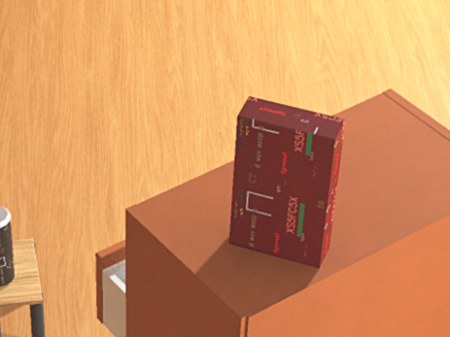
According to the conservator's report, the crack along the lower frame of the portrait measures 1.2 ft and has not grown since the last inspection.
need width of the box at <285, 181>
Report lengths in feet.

0.3 ft

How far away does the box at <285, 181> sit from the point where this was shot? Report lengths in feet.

4.8 ft

